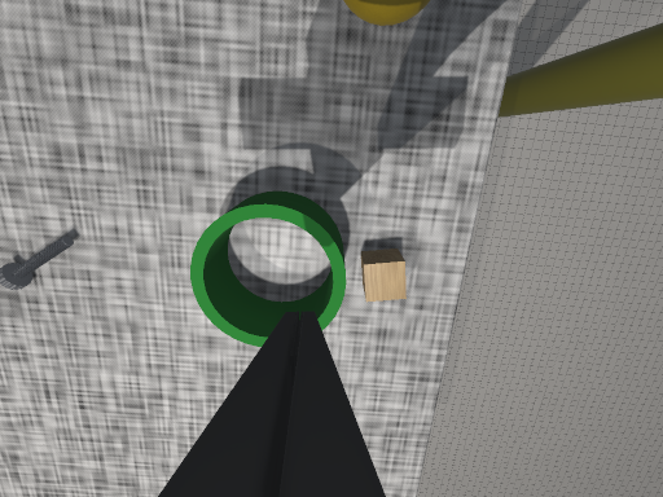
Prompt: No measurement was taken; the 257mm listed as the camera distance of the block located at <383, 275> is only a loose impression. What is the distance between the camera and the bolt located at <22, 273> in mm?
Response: approx. 238mm

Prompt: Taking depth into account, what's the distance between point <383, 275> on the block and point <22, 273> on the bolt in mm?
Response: approx. 250mm

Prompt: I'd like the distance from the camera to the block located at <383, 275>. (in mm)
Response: approx. 221mm

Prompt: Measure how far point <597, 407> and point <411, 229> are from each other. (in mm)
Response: approx. 1545mm

